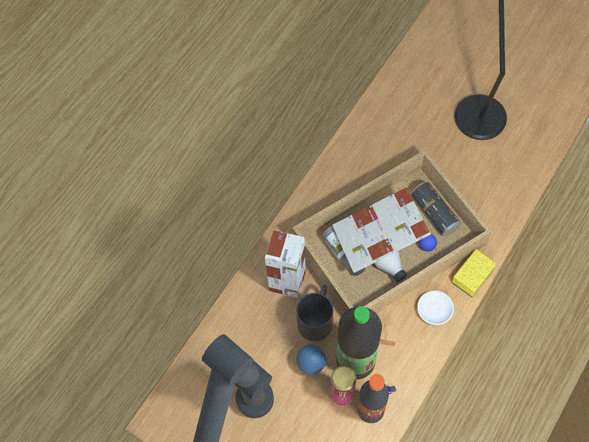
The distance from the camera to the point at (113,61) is 3.3 metres.
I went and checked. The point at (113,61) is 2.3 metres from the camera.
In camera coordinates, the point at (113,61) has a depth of 2.3 metres.
